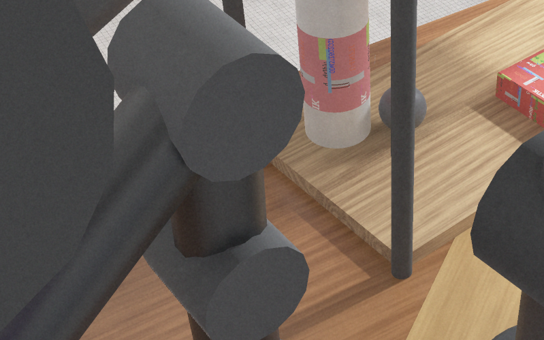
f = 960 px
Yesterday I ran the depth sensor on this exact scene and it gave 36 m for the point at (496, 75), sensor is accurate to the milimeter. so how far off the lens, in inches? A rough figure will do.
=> 36 m can't be right. It looks like about 36 inches.
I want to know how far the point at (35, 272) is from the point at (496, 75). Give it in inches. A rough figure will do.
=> ~30 inches
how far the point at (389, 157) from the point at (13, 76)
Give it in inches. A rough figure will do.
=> ~27 inches
